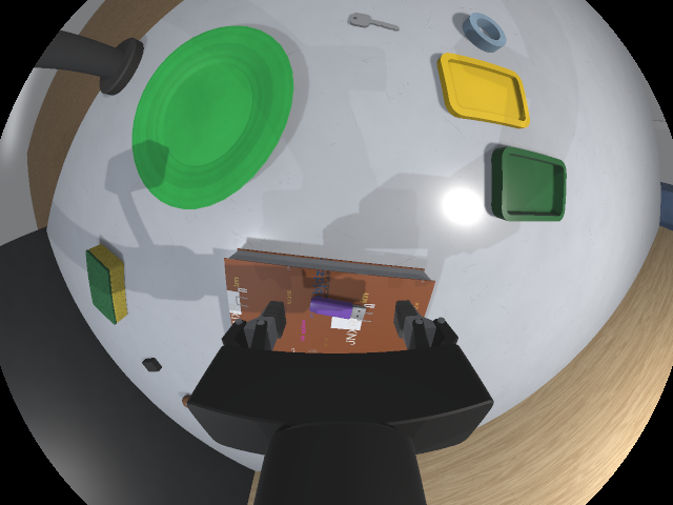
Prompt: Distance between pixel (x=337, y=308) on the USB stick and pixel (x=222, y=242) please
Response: 133mm

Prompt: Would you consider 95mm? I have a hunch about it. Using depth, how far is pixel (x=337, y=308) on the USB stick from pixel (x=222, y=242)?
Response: 133mm

